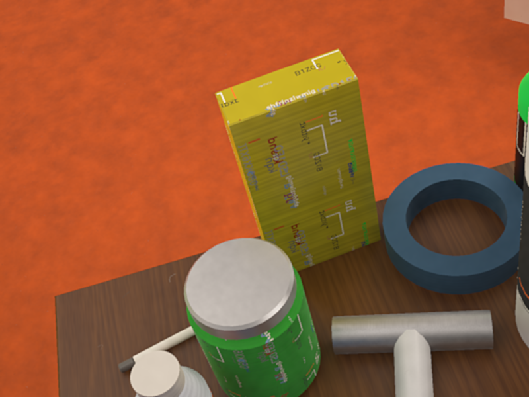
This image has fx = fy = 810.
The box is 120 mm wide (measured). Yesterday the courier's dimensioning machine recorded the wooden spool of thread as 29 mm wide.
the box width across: 120 mm.
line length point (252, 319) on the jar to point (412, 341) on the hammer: 167 mm.
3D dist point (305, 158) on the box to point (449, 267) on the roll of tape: 180 mm.
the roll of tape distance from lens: 783 mm.
